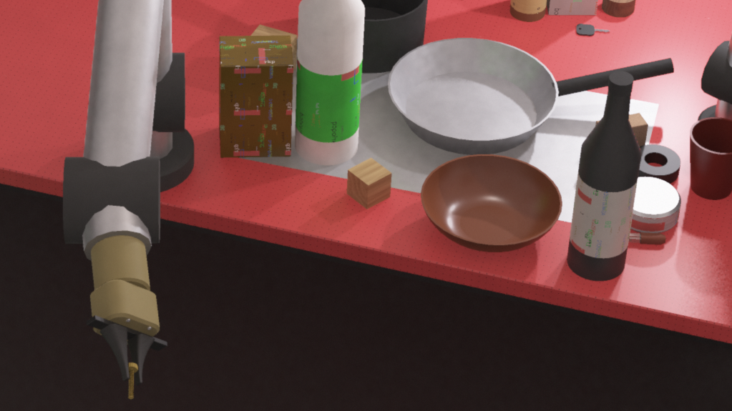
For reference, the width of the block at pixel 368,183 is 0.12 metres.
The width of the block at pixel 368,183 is 0.12 metres.
